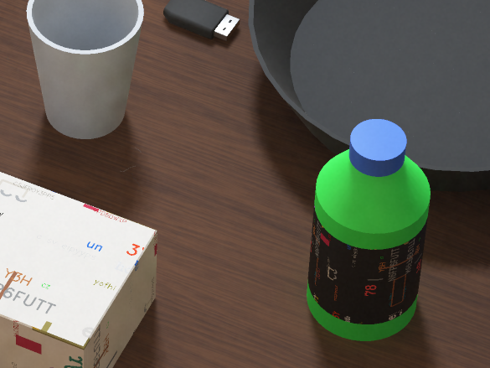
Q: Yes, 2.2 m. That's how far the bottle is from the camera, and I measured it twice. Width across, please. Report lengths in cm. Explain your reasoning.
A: Distance = 220.0 cm (from the question)
Edge pixels: (313, 224), (424, 235)
Size in the image = √((424 - 313)² + (235 - 224)²) = 112 px
Focal length ≈ 2920 px
Actual size = distance × size in the image / focal length = 220.0 × 112 / 2920 = 8.4 cm
